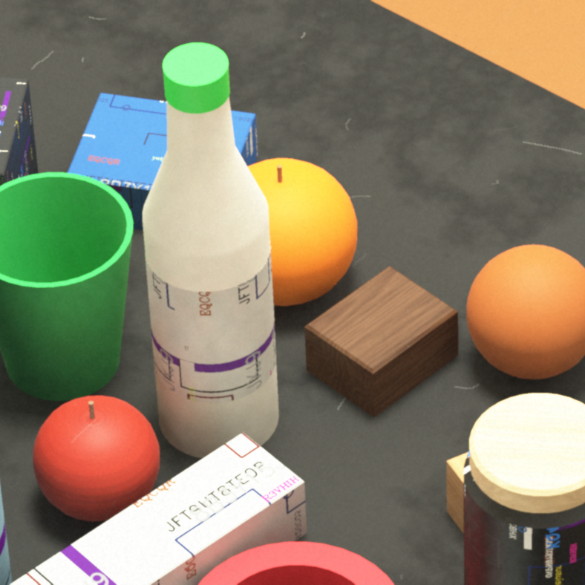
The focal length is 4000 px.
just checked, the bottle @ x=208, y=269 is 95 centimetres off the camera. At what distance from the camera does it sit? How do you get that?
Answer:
Depth = 95.0 cm (your figure)
Answer: 95.0 cm
